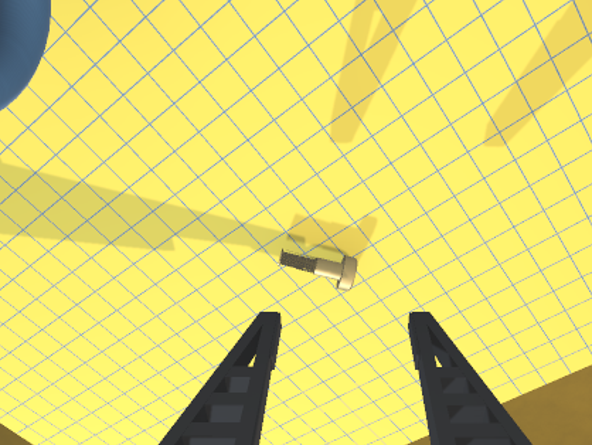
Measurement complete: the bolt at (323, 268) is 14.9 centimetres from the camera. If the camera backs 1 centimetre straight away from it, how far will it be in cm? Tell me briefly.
Going by the figure you gave, it's 15.9 centimetres.

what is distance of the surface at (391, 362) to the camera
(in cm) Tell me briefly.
The camera is separated from the surface at (391, 362) by 17.5 centimetres.

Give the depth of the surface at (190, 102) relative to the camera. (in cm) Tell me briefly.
The surface at (190, 102) sits 13.8 centimetres from the camera.

